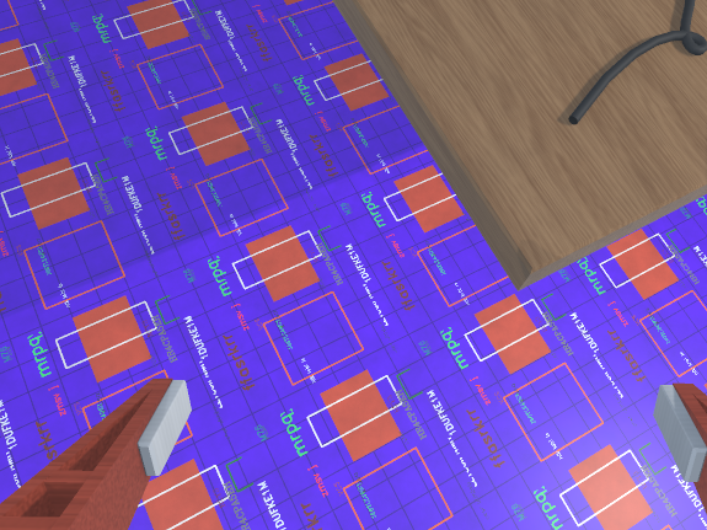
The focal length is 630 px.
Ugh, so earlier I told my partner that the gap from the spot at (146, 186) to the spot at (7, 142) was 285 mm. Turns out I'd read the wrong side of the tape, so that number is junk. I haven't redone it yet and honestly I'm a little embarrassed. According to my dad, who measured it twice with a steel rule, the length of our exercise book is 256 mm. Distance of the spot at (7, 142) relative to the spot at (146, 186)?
about 301 mm
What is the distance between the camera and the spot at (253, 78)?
about 1453 mm
